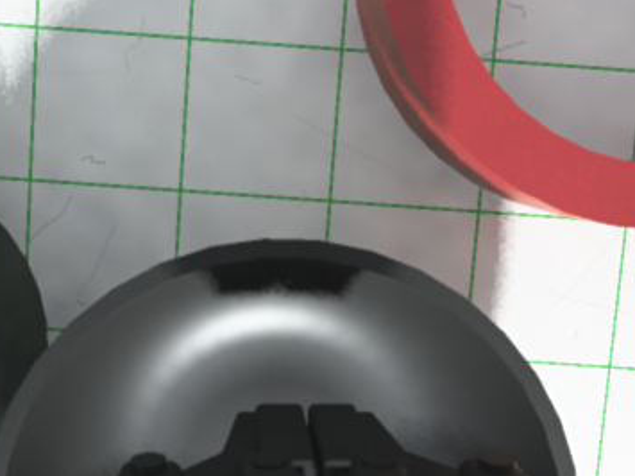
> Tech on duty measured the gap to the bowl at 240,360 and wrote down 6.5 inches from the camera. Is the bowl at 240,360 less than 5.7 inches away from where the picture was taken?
no
